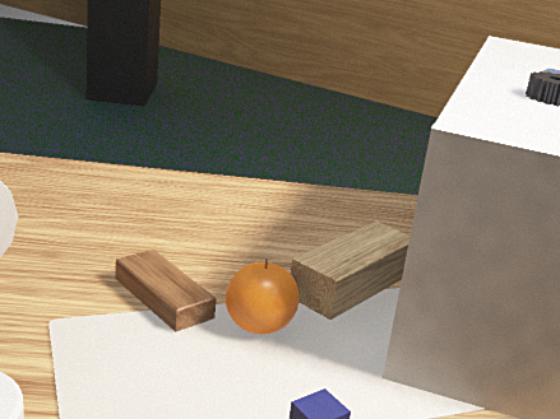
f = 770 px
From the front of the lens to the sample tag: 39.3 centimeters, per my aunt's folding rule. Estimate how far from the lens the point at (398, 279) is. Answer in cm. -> ~88.6 centimeters.
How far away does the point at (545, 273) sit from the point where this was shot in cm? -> ~62.5 centimeters.
